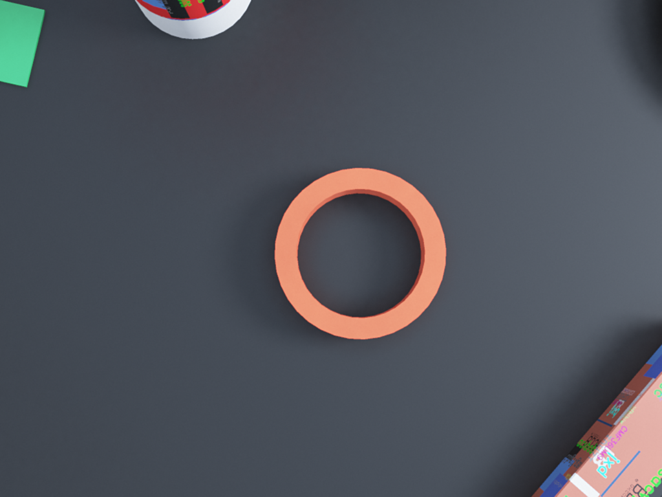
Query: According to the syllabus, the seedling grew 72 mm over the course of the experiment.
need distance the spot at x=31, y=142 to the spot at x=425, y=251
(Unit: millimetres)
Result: 251
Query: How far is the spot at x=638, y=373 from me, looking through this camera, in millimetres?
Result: 590
